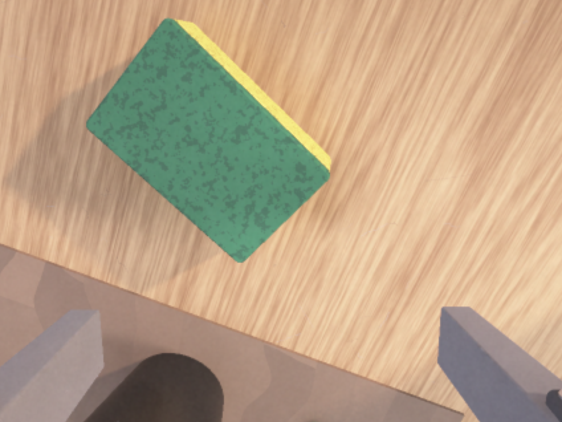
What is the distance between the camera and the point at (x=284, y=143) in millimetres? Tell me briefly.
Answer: I'd estimate 200 millimeters.
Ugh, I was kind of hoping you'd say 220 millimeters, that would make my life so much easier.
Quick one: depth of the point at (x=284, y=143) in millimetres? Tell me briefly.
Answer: That's 200 millimeters.
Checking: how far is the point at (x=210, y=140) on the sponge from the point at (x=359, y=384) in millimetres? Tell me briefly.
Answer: Around 163 millimeters, point to point.
